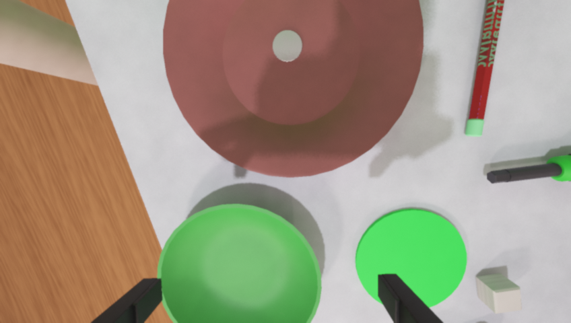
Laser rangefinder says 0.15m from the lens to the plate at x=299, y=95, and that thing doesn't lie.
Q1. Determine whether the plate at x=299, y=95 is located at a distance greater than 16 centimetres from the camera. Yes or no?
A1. no

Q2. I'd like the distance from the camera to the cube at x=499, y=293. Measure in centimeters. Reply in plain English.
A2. The cube at x=499, y=293 has a depth from the camera of 14.7 centimetres.

